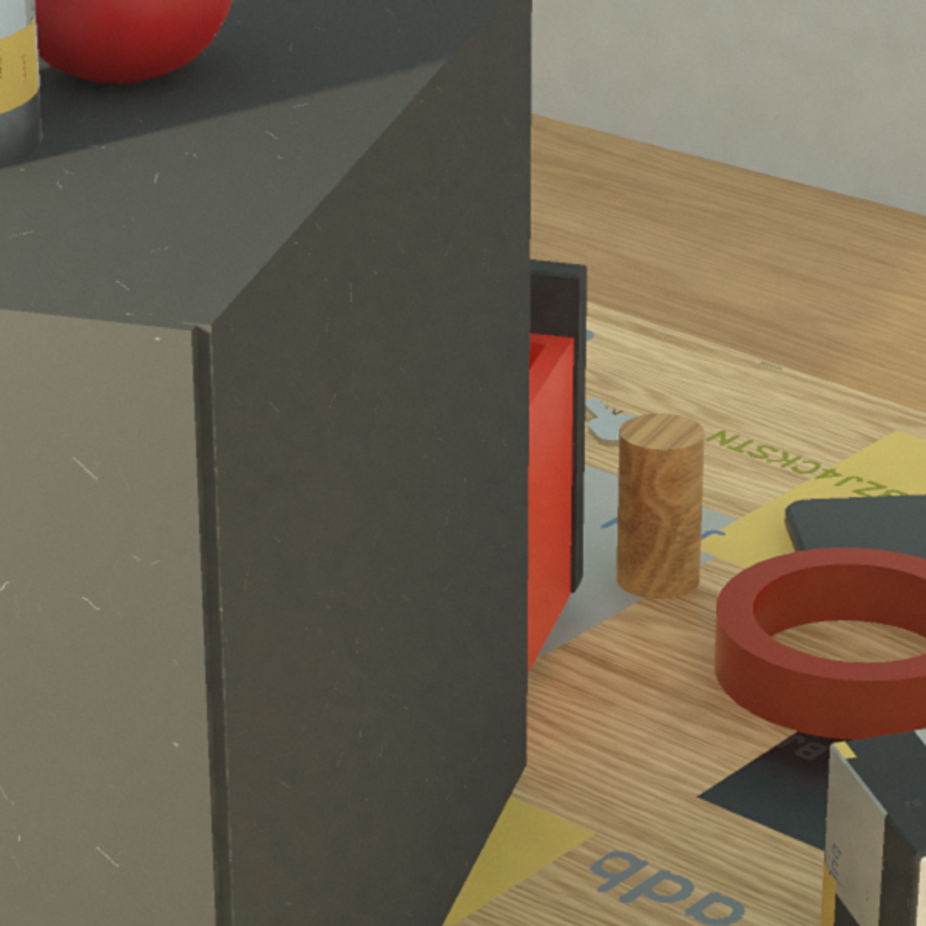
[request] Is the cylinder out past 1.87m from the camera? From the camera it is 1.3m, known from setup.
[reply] No.
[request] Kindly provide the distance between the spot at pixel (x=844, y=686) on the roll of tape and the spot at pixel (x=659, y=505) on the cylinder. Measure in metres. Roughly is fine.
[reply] 0.13
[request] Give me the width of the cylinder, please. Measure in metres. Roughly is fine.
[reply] 0.03
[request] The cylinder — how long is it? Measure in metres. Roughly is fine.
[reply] 0.07
